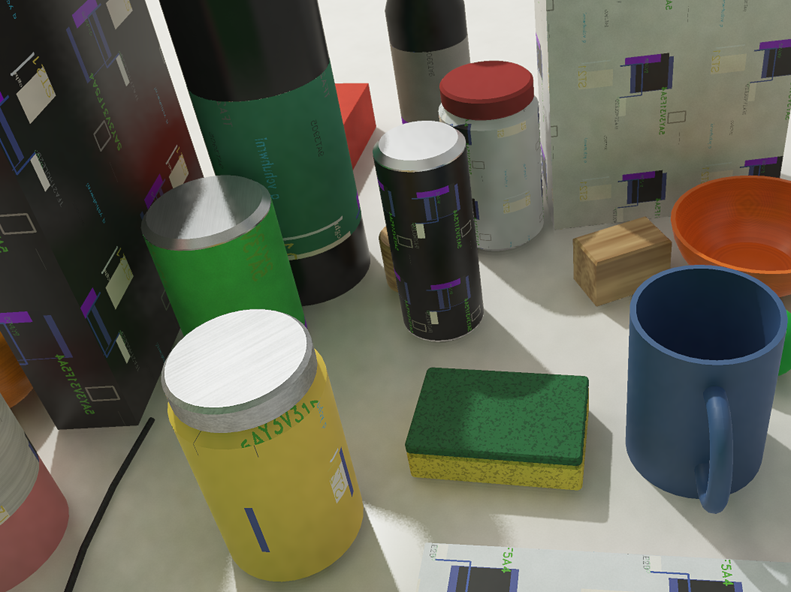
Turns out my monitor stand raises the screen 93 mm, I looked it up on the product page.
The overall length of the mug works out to 118 mm.
